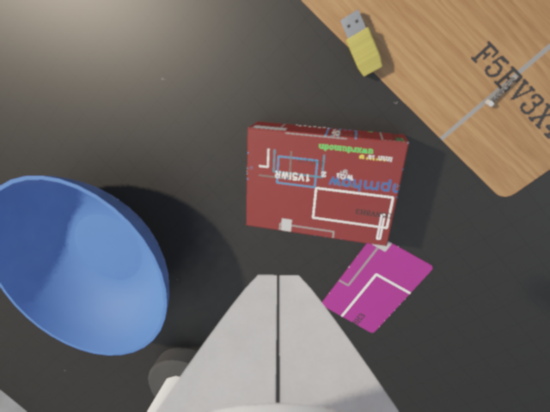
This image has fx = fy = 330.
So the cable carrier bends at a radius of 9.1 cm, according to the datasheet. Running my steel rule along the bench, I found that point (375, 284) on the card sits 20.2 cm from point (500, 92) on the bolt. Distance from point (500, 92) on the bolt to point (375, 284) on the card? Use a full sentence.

In the real scene, point (375, 284) on the card and point (500, 92) on the bolt are separated by 20.2 cm, point to point.

